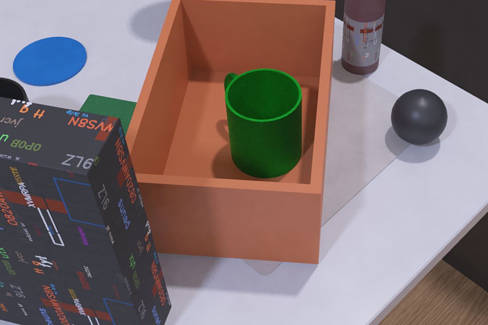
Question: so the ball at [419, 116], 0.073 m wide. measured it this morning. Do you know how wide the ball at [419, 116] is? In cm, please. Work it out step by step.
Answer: Real size = 7.3 cm, as given
Answer: 7.3 cm
